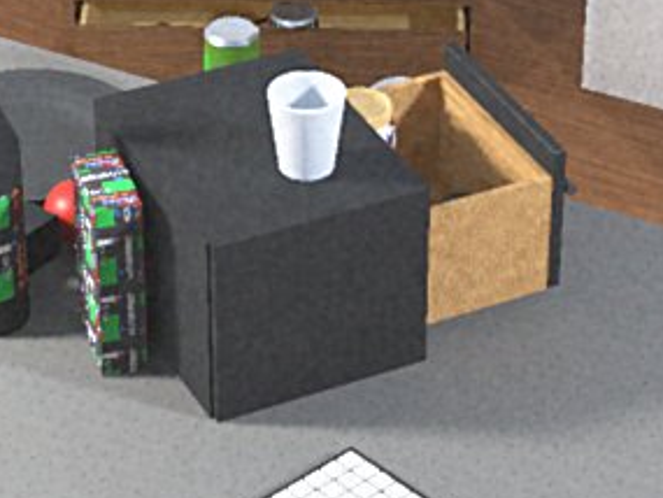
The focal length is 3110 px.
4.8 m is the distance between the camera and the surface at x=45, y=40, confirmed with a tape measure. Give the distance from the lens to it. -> 4.8 m
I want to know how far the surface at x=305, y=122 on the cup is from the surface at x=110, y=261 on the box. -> ~0.2 m
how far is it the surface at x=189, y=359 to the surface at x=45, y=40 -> ~2.2 m
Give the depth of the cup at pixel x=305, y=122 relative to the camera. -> ~2.6 m
